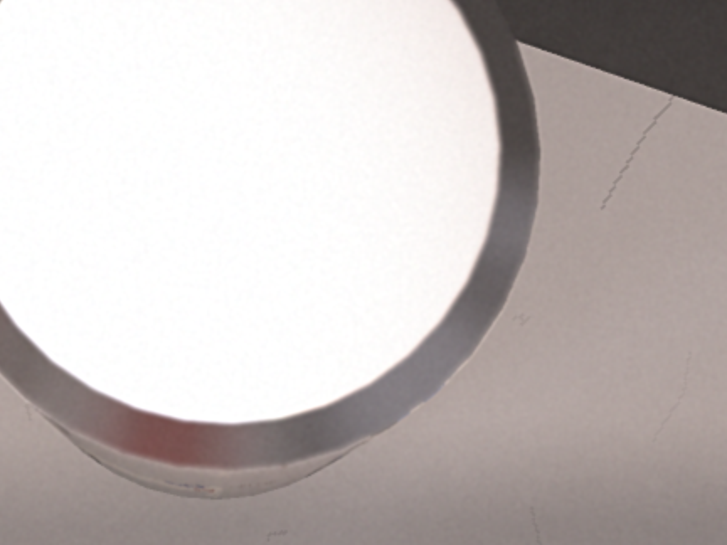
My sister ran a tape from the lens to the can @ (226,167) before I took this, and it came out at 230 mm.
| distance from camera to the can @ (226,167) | 230 mm |
